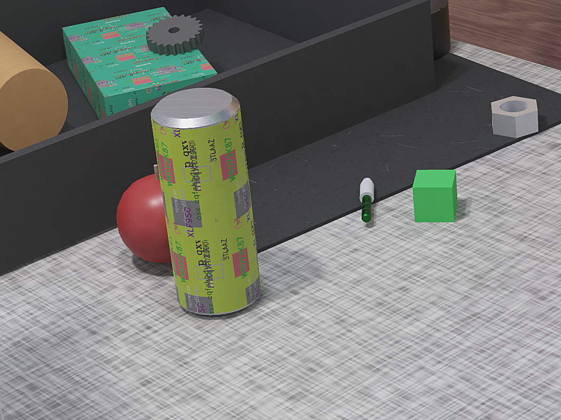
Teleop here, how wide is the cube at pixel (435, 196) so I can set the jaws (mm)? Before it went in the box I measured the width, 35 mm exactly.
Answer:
35
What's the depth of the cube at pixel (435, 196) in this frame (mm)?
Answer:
1374
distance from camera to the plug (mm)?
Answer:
1407
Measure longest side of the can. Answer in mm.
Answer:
173
